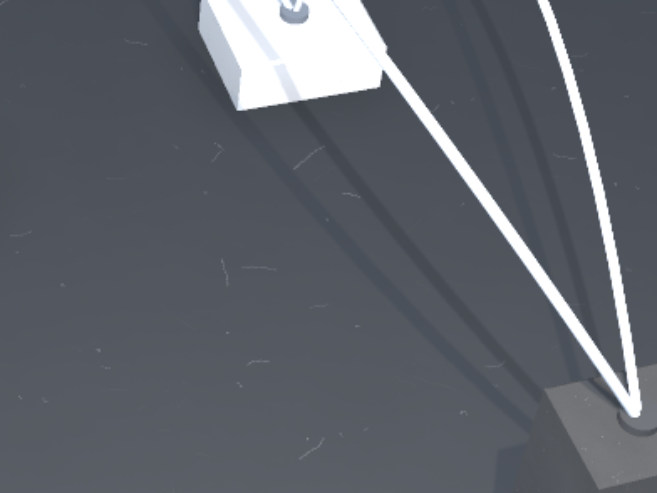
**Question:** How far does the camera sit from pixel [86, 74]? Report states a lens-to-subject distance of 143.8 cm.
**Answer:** The answer is 143.8 cm.

